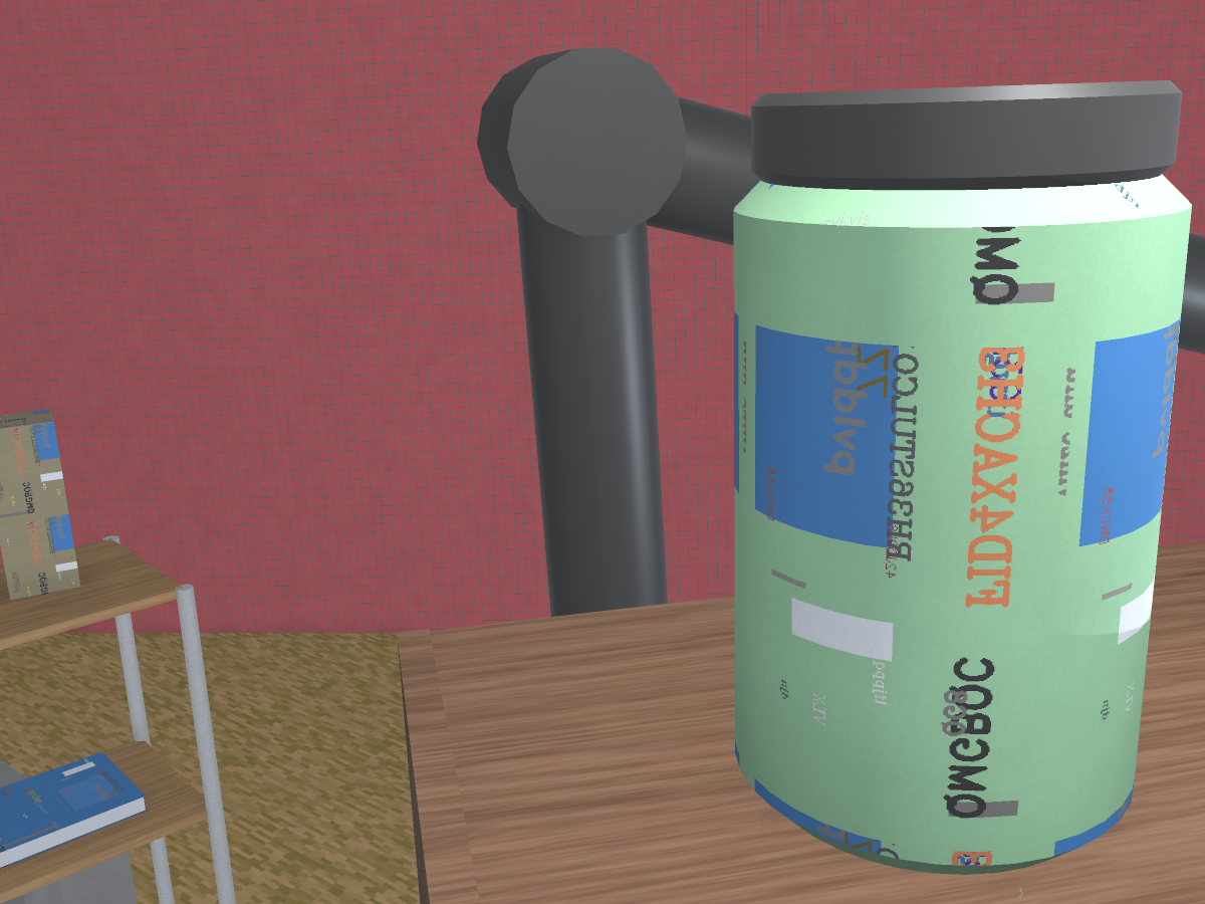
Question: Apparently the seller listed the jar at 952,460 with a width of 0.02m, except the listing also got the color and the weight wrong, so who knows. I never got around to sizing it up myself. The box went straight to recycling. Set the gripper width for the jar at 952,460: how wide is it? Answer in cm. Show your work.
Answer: Depth: about 21.6 cm
Endpoints: (734, 477), (1164, 477)
Size in pixels = 1164 - 734 = 430 px
Focal length: about 1220 px
Real size = depth * size in pixels / focal length = 21.6 * 430 / 1220 = 7.6 cm
